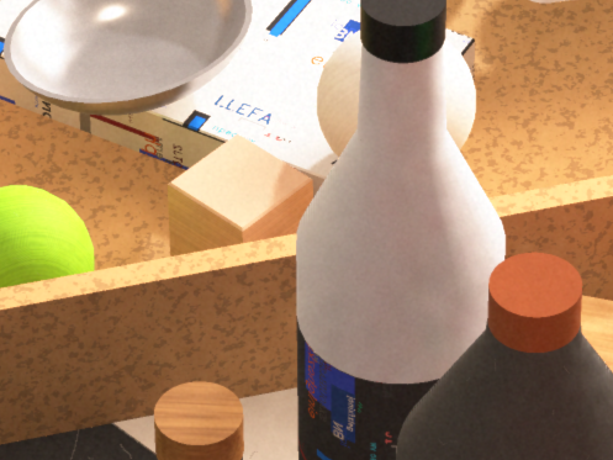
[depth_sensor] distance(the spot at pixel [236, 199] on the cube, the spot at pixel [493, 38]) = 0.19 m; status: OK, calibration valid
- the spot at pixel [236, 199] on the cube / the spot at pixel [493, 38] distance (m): 0.19
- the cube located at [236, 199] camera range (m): 1.84
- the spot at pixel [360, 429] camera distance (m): 1.63
